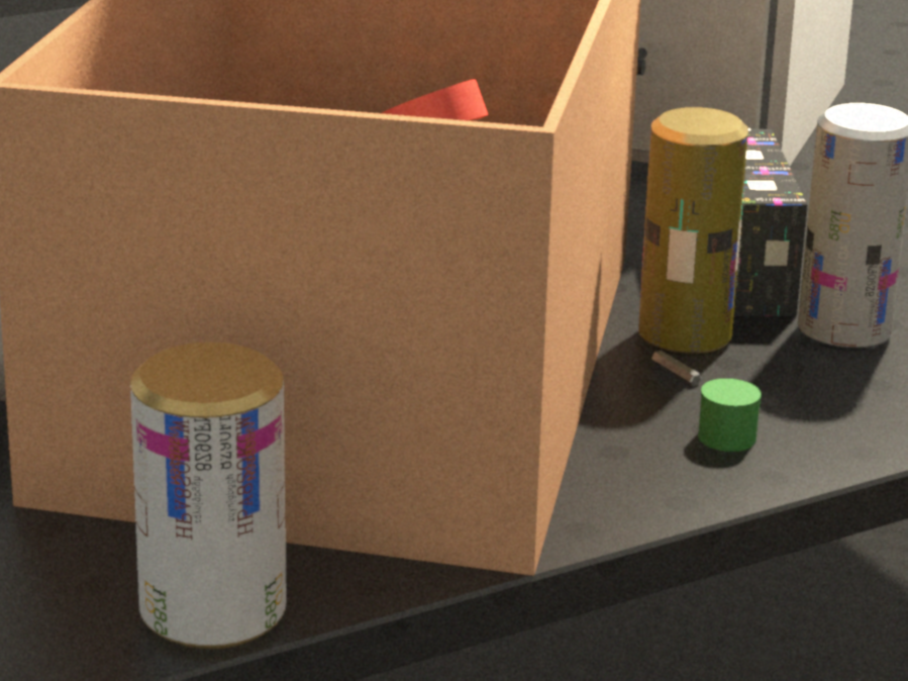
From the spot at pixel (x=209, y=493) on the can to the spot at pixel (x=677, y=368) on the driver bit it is 37 cm.
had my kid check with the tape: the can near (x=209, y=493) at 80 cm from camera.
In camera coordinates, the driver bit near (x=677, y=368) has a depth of 105 cm.
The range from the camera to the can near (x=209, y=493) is 80 cm.
